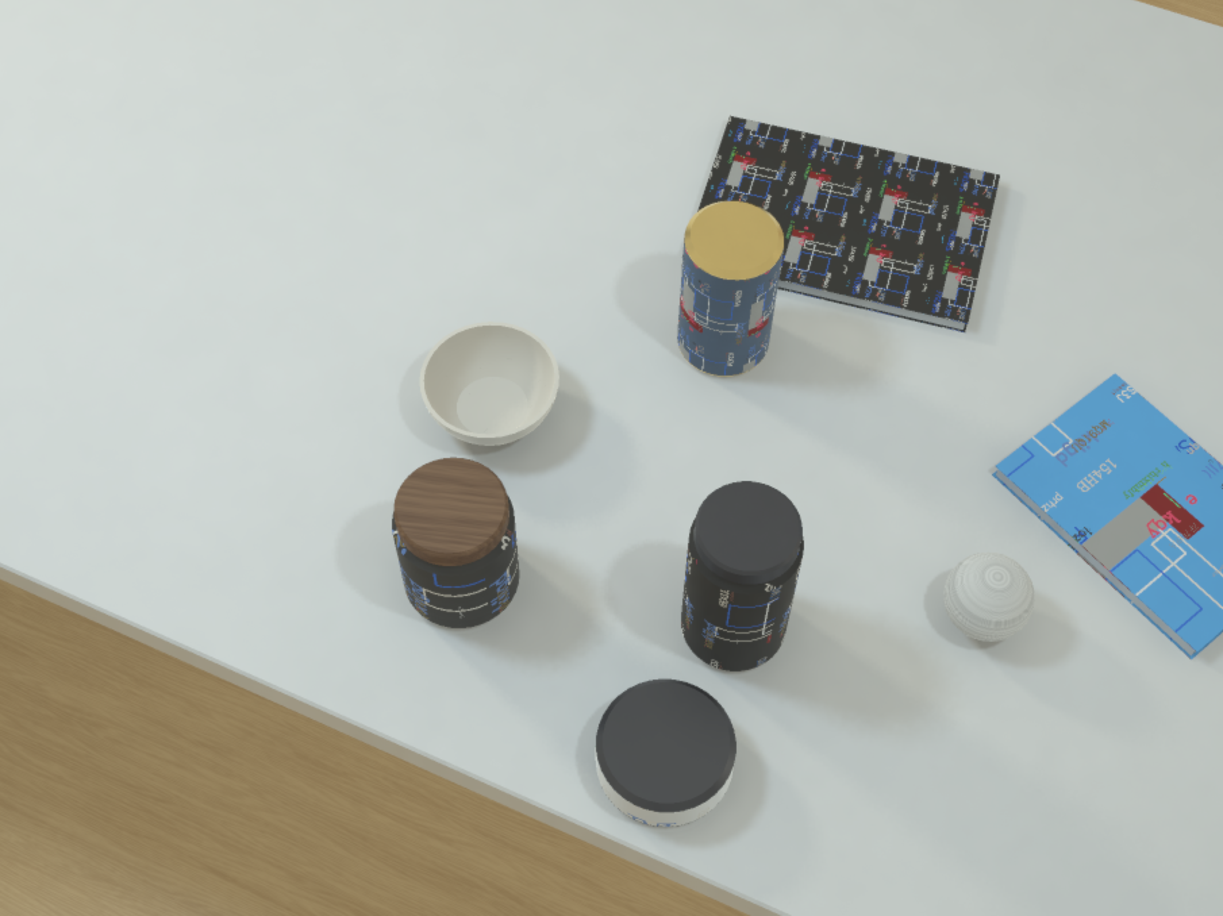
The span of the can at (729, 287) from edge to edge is 6.3cm.
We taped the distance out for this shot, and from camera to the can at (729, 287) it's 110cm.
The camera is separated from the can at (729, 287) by 110cm.
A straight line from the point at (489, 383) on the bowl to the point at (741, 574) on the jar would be 30.1cm long.
